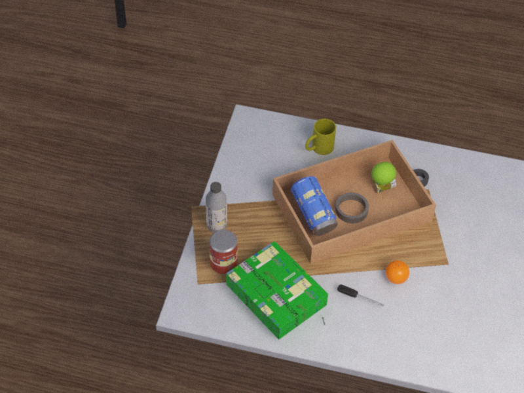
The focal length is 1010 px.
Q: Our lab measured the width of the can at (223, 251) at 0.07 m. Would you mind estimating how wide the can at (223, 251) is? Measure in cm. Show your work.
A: Physical size ≈ 7.0 cm, as given
No estimate is needed, so the answer is 7.0 cm.
